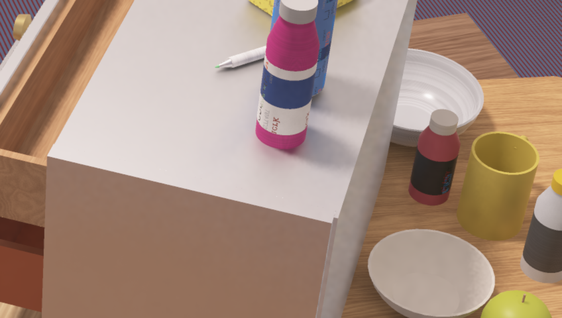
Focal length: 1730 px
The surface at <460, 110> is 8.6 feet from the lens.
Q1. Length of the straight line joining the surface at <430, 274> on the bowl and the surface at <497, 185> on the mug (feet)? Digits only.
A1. 0.5

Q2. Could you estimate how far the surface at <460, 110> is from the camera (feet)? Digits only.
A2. 8.6

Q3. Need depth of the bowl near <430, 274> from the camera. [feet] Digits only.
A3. 7.7

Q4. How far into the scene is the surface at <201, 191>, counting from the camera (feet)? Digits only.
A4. 5.9

